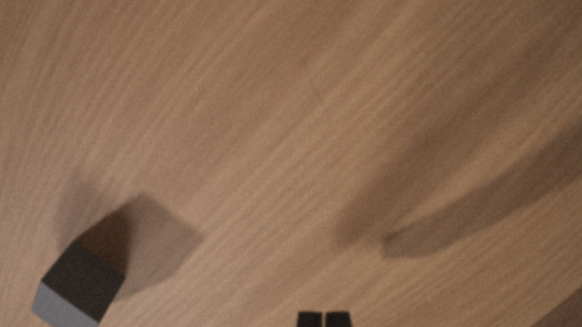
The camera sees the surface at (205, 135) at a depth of 10.6 cm.
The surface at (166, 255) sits 12.6 cm from the camera.
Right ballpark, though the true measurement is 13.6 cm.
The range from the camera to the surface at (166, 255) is 13.6 cm.
